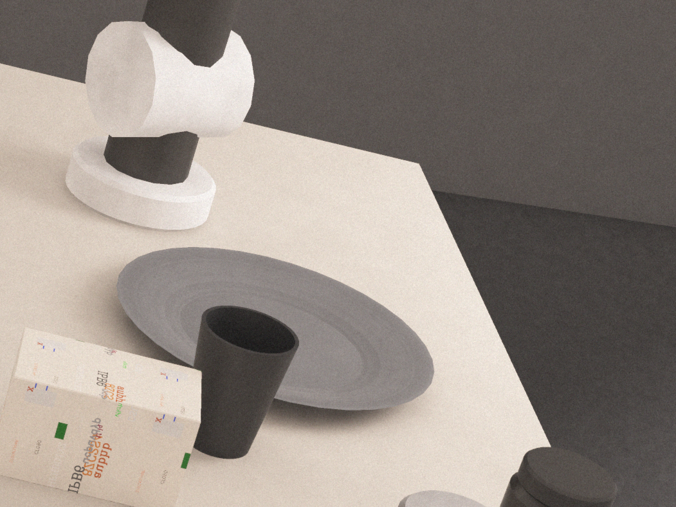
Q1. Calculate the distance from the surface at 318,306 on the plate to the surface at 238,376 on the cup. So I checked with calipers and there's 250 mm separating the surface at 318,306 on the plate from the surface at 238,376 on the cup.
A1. 250 mm.

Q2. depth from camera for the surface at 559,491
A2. 931 mm.

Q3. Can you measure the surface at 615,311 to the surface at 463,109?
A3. 495 mm.

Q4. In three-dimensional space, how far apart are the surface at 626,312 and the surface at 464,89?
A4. 521 mm.

